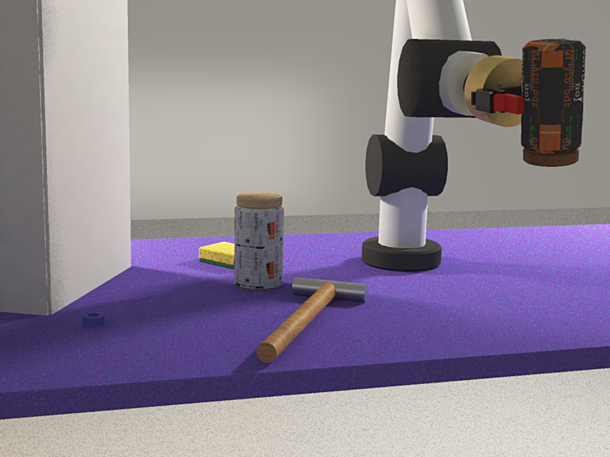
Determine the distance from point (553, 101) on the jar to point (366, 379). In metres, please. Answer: 0.38 m
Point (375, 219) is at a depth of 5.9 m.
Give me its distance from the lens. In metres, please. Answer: 5.9 m
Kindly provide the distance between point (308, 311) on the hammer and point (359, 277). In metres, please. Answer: 0.272 m
